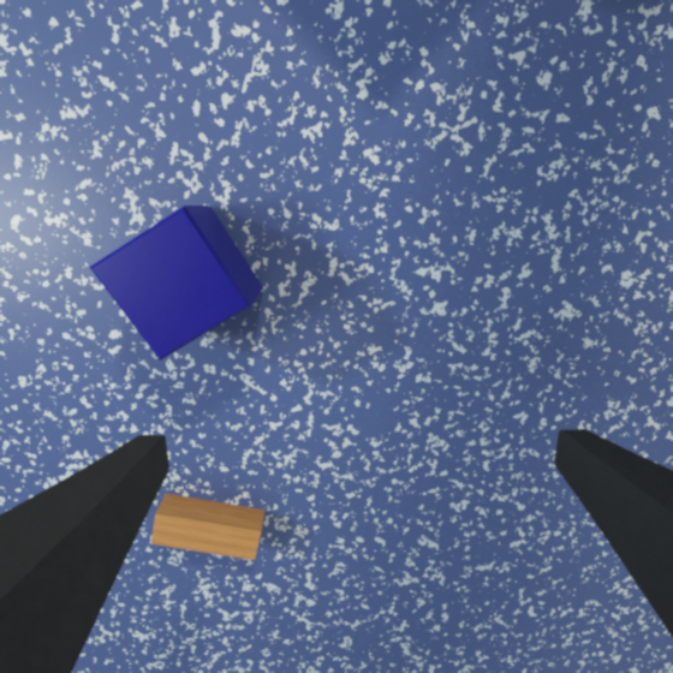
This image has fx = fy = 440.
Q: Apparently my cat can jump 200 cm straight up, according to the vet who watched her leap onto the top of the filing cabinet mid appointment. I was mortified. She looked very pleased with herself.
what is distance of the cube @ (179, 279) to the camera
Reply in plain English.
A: Relative to the camera, the cube @ (179, 279) sits at a depth of 19.4 cm.
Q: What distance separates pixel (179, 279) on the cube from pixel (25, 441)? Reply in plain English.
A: Measured point to point, pixel (179, 279) on the cube and pixel (25, 441) are 16.5 cm apart.
